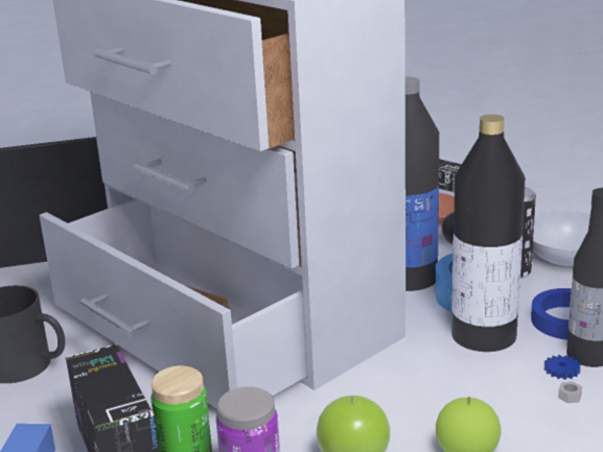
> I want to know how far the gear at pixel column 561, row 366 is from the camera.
approximately 124.8 cm
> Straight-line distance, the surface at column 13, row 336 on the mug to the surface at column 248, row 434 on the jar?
approximately 40.2 cm
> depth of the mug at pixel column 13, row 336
approximately 126.3 cm
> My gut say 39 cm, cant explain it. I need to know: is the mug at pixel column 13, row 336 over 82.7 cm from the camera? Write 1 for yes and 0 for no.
1
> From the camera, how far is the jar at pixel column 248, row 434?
approximately 102.3 cm
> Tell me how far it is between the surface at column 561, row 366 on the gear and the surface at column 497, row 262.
approximately 15.6 cm
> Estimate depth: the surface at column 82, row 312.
approximately 139.1 cm
